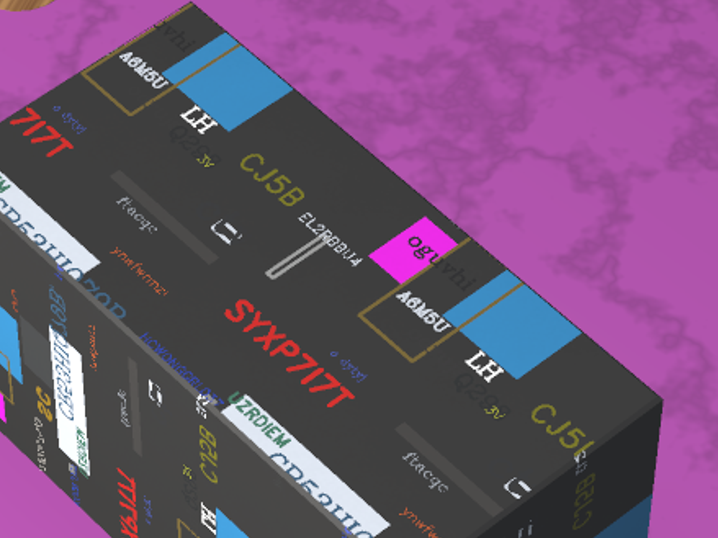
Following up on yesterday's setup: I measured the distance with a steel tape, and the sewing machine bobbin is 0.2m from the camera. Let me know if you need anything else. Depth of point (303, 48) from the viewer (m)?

~0.817m

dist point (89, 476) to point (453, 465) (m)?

~0.095m

